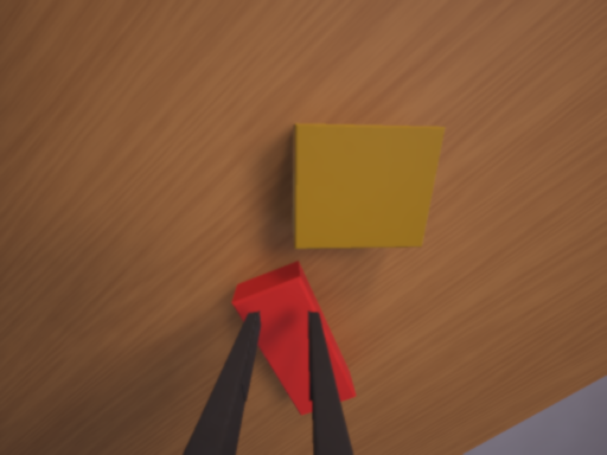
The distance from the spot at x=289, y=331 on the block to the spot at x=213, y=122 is 3.8 inches.
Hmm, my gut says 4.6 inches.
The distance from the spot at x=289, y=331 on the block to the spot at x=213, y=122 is 3.8 inches.
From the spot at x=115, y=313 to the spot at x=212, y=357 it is 2.2 inches.
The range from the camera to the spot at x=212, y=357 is 5.8 inches.
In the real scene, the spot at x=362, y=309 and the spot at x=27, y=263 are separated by 6.4 inches, point to point.
